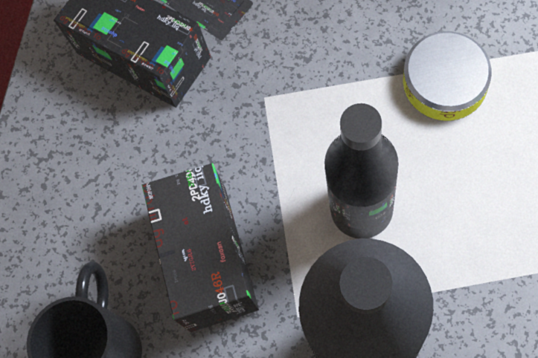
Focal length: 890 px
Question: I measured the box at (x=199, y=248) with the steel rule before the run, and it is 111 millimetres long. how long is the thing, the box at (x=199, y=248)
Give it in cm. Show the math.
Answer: Actual span = 11.1 cm (as stated)
There's nothing to calculate: the length is 11.1 cm.
